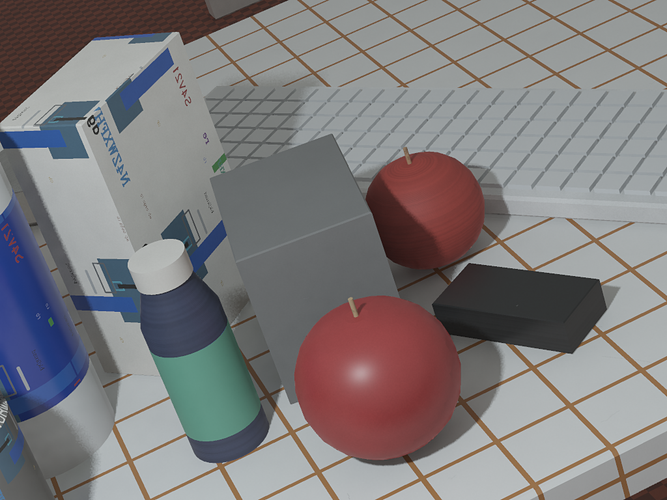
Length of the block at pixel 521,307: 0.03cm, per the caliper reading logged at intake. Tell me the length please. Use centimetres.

That 0.03cm doesn't fit this picture. I'd estimate 8.8cm.

